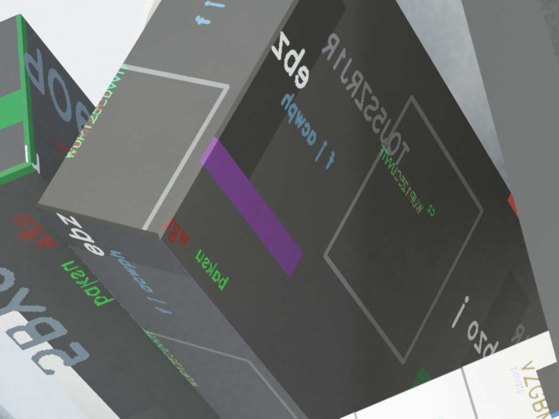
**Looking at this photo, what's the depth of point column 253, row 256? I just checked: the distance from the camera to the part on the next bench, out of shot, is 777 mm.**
Approx. 503 mm

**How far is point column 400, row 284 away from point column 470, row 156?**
Approx. 40 mm

